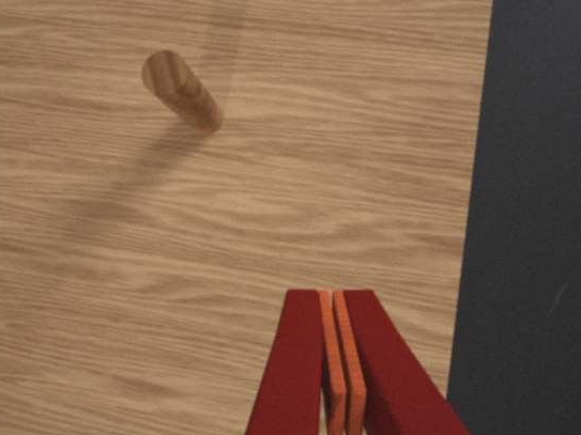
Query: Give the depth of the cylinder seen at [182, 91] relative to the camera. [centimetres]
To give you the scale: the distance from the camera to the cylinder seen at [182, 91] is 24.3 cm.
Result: 24.3 cm
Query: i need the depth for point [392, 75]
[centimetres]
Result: 31.6 cm
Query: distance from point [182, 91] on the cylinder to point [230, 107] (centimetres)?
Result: 8.3 cm
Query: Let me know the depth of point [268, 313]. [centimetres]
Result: 31.3 cm
